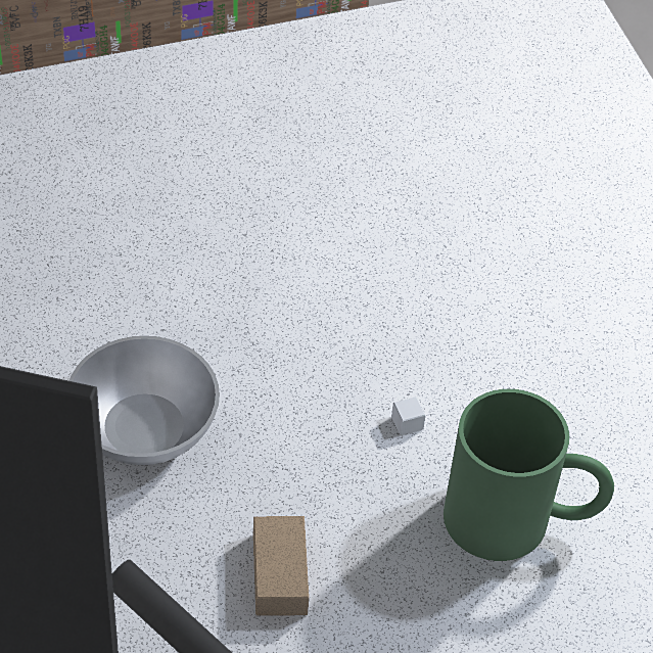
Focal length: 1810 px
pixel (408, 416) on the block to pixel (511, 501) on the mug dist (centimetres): 14
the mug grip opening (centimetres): 10
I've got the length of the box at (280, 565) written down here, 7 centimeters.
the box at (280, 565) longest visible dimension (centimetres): 7
